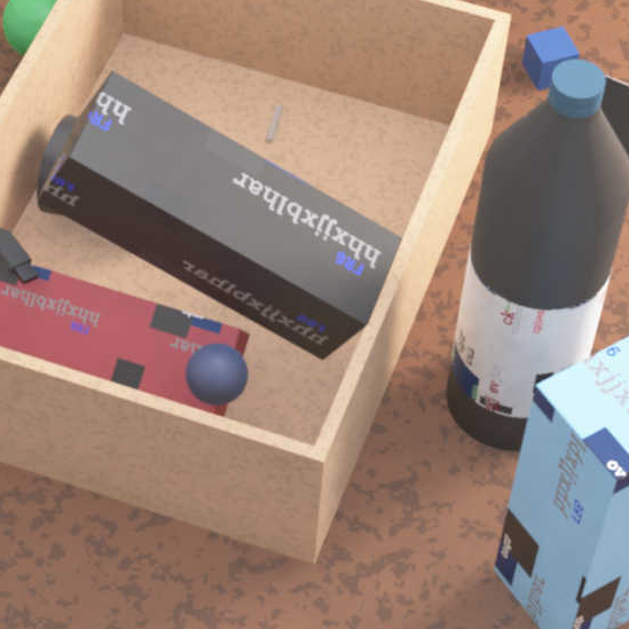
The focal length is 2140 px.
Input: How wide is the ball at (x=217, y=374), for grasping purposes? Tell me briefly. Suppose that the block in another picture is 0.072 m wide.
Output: Probably around 0.04 m.
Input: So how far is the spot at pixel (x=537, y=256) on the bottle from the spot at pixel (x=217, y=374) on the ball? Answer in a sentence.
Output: They're about 0.22 m apart.
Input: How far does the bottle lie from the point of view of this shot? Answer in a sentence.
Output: The camera is 1.26 m from the bottle.
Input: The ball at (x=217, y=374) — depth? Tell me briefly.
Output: 1.34 m from the camera.
